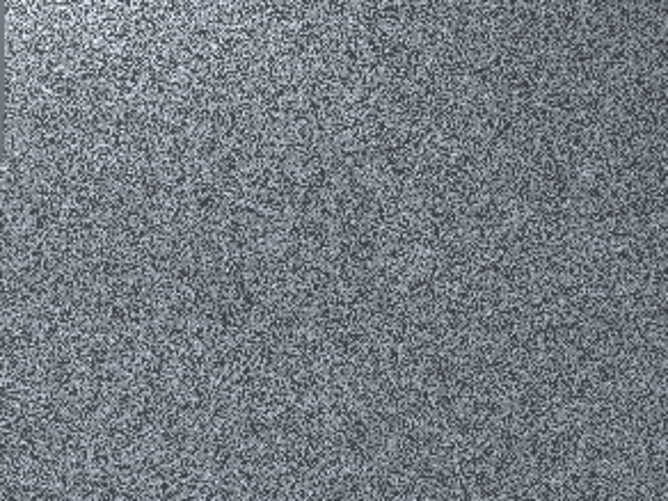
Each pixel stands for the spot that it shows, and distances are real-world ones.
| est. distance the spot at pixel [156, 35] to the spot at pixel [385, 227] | 0.29 m |
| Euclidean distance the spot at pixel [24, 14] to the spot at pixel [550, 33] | 0.73 m |
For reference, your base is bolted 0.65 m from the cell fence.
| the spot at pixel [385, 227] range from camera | 1.86 m |
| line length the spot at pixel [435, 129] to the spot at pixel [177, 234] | 0.42 m |
